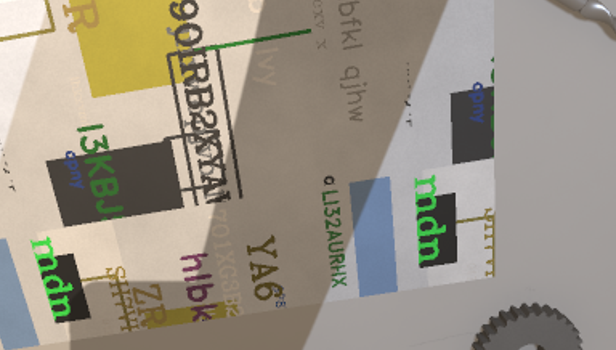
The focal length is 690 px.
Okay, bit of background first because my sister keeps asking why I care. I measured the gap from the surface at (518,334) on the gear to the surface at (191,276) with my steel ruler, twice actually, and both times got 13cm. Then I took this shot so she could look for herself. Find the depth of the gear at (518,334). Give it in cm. 28cm from the camera.
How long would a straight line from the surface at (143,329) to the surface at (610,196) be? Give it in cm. It comes to 18cm.
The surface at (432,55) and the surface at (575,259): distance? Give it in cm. 10cm
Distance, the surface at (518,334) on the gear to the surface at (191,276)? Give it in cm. 13cm
